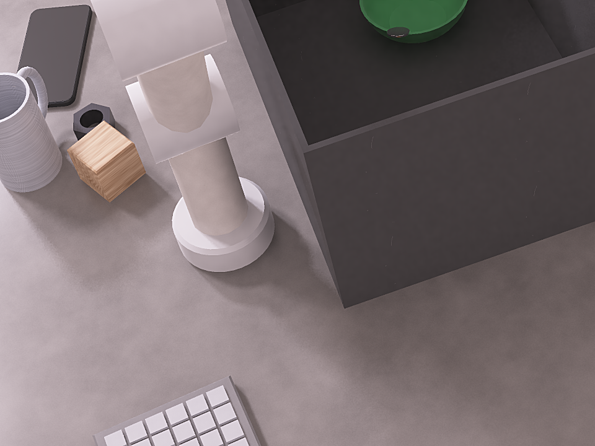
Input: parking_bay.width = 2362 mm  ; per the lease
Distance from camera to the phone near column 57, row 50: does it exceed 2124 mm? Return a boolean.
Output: False
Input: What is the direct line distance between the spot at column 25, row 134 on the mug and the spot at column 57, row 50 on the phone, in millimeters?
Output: 192 mm or so.
